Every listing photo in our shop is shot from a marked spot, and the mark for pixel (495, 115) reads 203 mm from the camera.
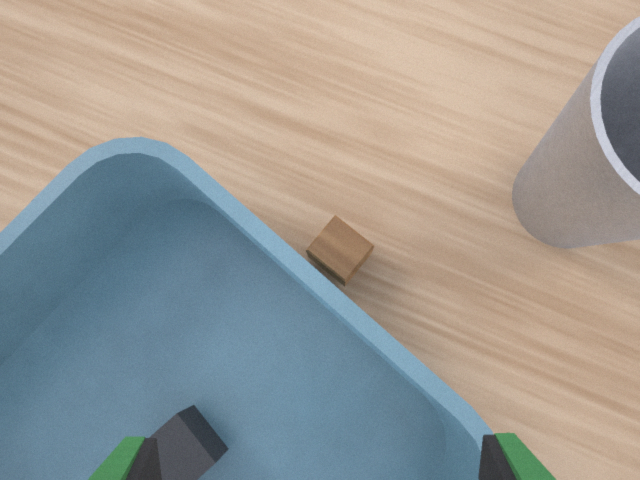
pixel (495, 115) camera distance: 203 mm
